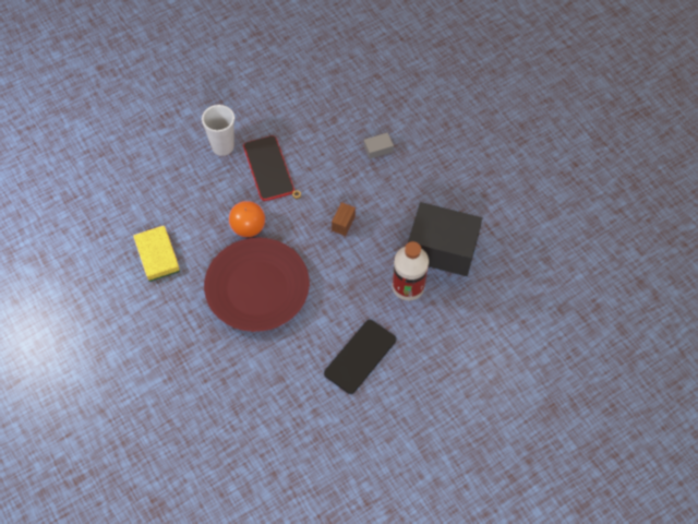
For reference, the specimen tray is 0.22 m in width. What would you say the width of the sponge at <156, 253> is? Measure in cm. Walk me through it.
Depth: about 213.0 cm
Endpoints: (141, 258), (172, 248)
Apparent size = sqrt((172 - 141)^2 + (258 - 248)^2) = 33 px
Focal length: about 1070 px
Physical size = depth * apparent size / focal length = 213.0 * 33 / 1070 = 6.6 cm
